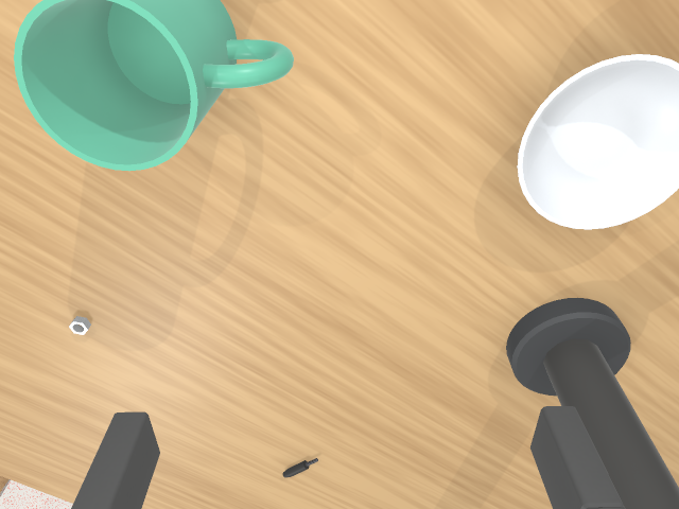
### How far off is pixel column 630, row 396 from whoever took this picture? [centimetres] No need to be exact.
45

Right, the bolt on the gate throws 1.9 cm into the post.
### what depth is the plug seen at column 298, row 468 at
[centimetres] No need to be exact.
50

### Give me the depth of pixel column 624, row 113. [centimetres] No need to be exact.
31

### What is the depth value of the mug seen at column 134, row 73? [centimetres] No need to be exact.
30

